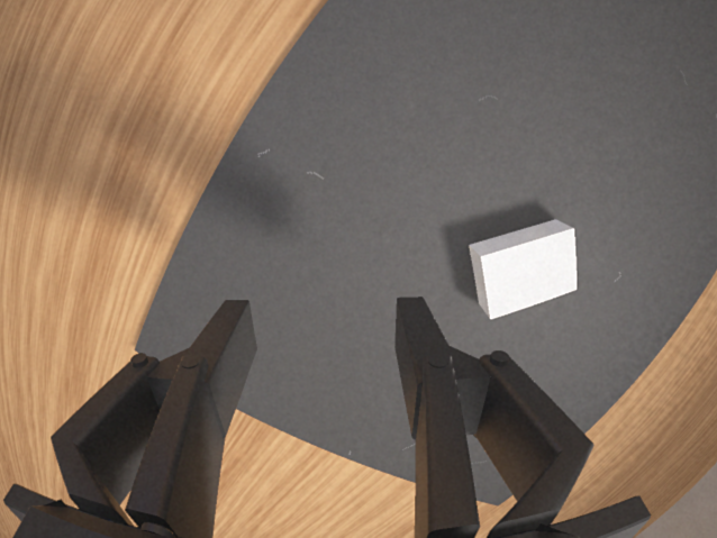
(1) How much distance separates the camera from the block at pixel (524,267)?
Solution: 15.2 cm
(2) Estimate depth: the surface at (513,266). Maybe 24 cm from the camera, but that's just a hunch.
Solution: 15.1 cm
